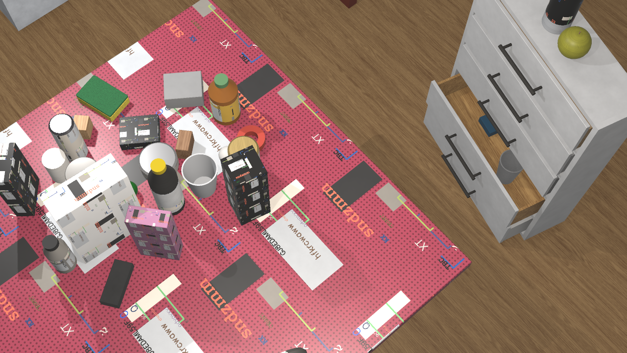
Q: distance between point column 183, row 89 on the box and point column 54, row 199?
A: 0.45 m
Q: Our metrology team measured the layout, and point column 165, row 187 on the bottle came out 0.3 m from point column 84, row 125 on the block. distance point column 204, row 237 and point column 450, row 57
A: 1.57 m
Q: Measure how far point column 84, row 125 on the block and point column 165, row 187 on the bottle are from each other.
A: 0.3 m
